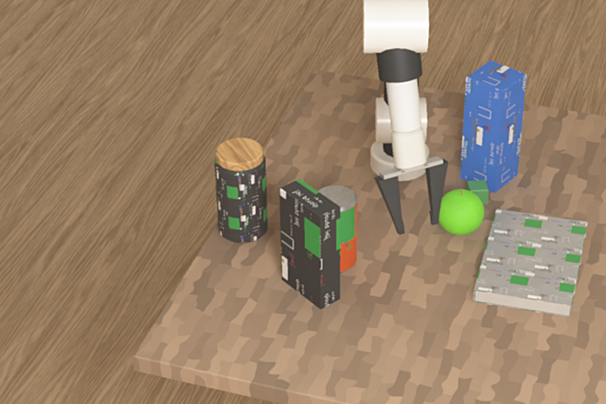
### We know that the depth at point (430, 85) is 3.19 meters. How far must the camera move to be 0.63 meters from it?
2.56 meters

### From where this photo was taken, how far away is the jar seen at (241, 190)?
1.71 meters

